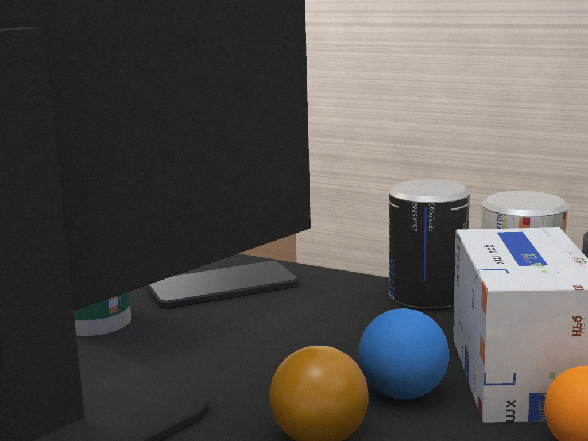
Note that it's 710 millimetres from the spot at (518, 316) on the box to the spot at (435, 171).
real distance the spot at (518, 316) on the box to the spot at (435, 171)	710 millimetres
